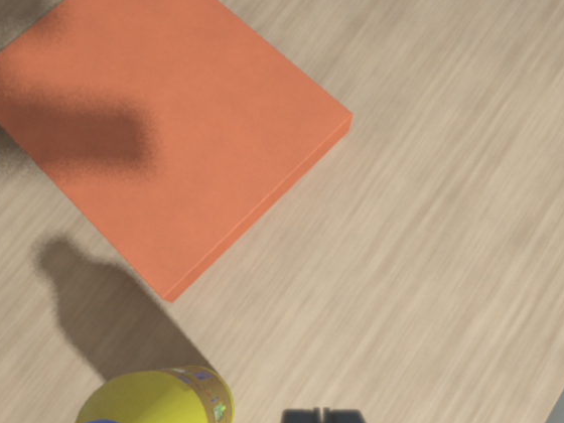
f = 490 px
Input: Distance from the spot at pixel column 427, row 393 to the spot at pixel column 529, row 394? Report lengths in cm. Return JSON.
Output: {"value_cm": 7}
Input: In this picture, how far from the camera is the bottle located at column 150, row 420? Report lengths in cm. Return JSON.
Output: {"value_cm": 20}
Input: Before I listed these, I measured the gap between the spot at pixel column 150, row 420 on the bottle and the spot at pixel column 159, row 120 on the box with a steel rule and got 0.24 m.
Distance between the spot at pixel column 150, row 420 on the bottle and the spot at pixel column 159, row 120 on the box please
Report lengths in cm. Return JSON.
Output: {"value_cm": 24}
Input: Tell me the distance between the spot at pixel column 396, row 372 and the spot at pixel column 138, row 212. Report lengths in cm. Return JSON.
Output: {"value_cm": 22}
